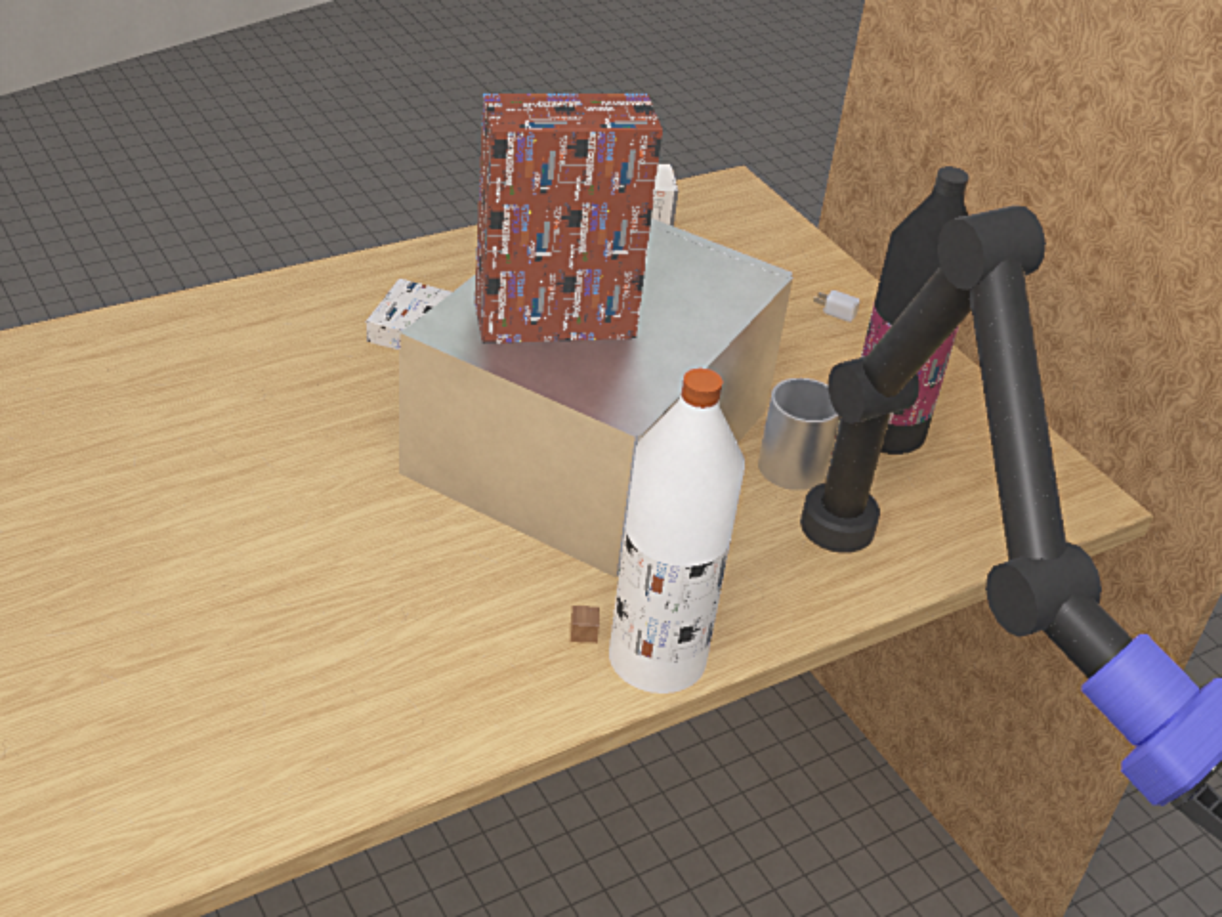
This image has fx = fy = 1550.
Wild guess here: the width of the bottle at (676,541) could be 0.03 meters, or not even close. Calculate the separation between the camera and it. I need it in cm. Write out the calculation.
Real span ≈ 8.5 cm
Opposite edges: (626, 520), (729, 540)
Apparent span = √((729 - 626)² + (540 - 520)²) = 105 px
Distance from the camera = focal length × real span / apparent span = 1550 × 8.5 / 105 = 125.5 cm
